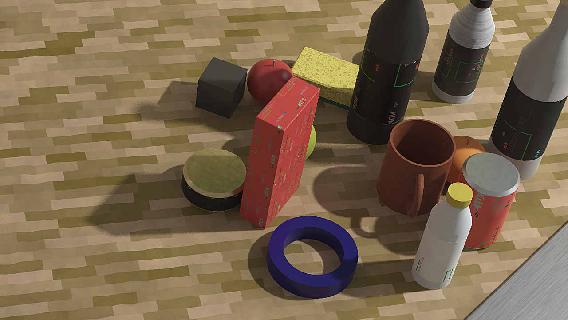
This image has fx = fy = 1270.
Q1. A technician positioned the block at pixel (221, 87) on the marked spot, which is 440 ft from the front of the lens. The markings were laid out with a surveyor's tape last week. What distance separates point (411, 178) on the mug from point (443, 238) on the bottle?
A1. 0.4 ft

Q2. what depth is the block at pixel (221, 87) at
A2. That 440 ft doesn't fit this picture. I'd estimate 5.6 ft.

